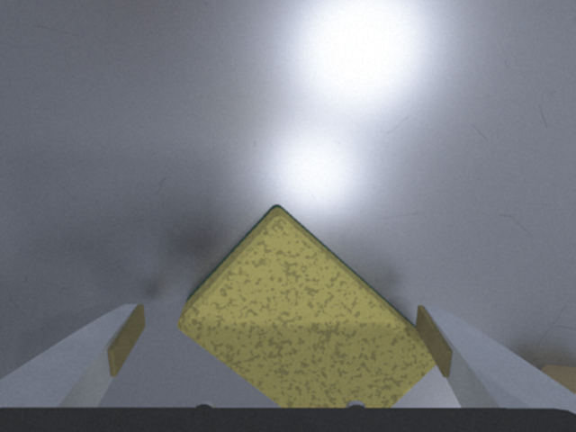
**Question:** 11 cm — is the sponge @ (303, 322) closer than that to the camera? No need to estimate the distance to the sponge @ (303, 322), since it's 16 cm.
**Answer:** No.

